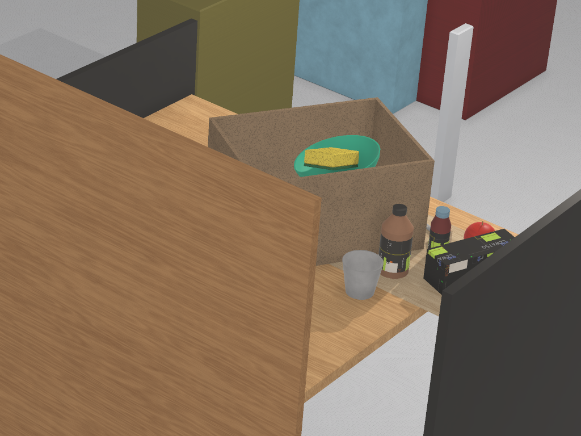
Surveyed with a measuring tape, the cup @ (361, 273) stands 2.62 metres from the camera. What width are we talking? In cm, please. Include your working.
Depth: about 262.0 cm (as stated)
Endpoints: (344, 274), (379, 274)
Apparent size = 379 - 344 = 35 px
Focal length: about 1690 px
Actual size = depth * apparent size / focal length = 262.0 * 35 / 1690 = 5.4 cm
